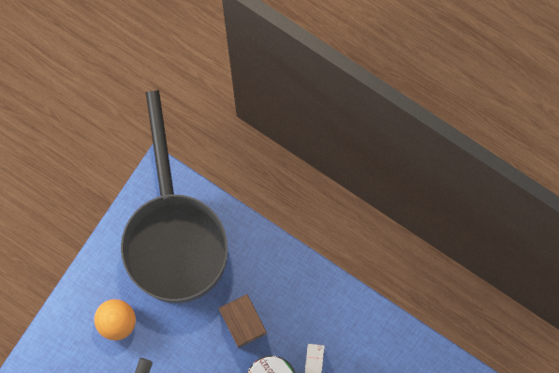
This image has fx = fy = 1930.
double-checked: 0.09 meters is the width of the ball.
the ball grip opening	0.09 meters
